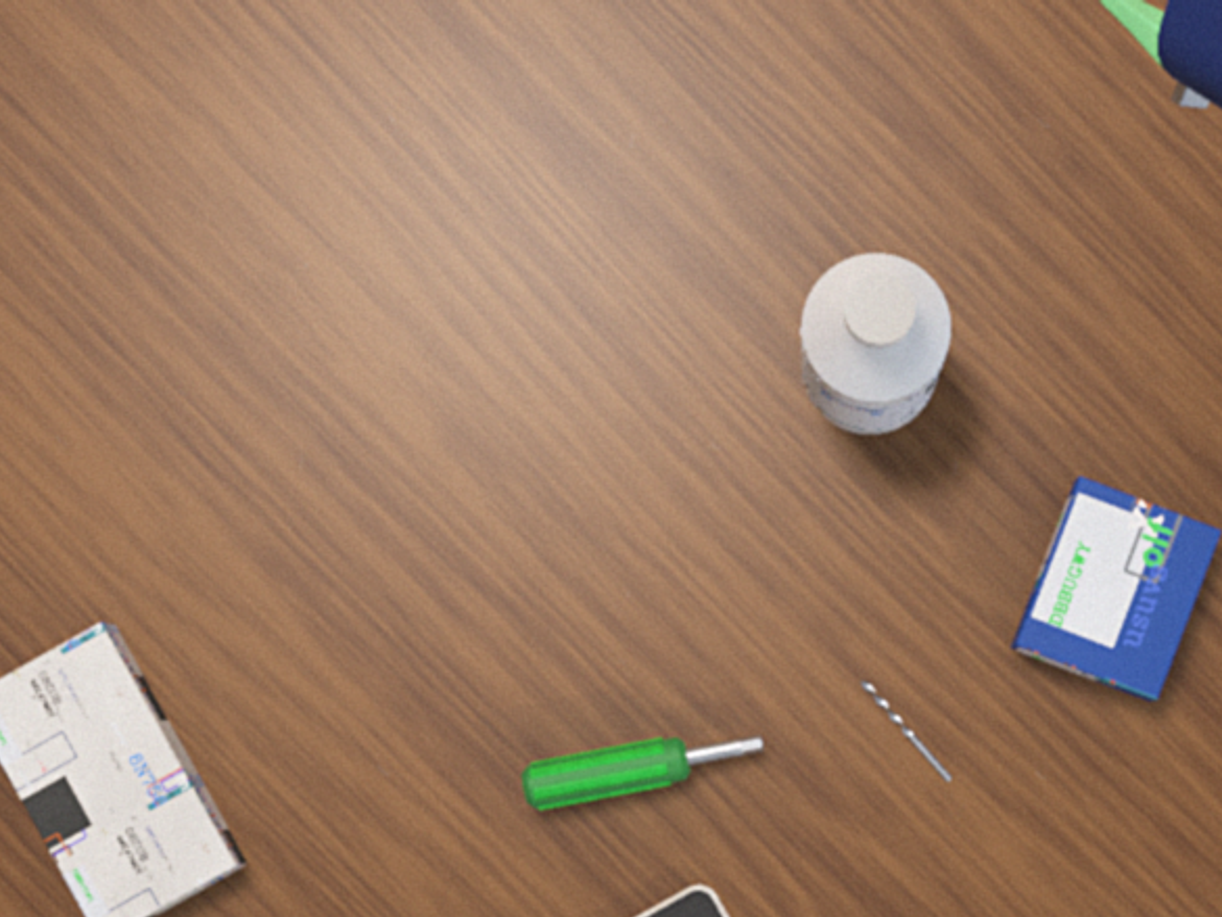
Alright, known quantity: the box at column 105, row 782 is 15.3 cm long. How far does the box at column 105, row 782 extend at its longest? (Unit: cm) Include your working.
Real span ≈ 15.3 cm (from the question)
Answer: 15.3 cm
